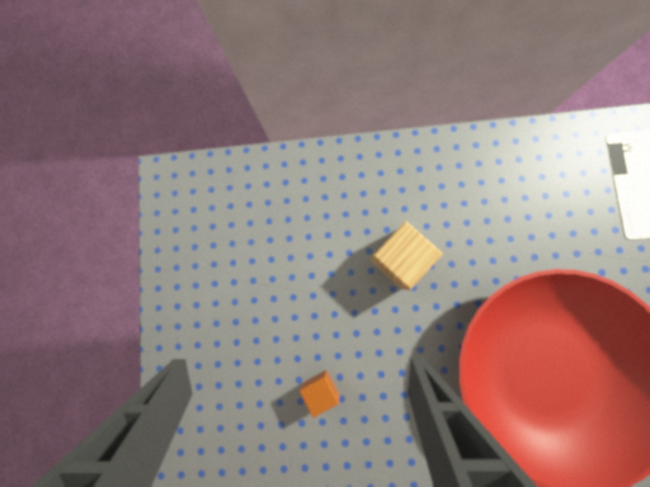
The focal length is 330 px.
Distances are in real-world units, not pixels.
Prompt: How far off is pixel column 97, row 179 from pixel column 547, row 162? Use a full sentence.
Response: Going straight from pixel column 547, row 162 to pixel column 97, row 179 covers 1203mm.

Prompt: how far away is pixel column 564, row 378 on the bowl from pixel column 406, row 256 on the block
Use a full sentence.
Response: From pixel column 406, row 256 on the block to pixel column 564, row 378 on the bowl it is 151mm.

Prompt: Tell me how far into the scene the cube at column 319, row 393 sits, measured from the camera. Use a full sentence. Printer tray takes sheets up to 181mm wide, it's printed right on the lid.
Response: The z-distance from the camera to the cube at column 319, row 393 is 237mm.

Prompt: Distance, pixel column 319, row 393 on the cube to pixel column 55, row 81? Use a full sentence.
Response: Measured in 3D, the distance from pixel column 319, row 393 on the cube to pixel column 55, row 81 is 1403mm.

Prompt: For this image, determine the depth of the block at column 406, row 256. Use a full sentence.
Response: The block at column 406, row 256 has a depth from the camera of 231mm.

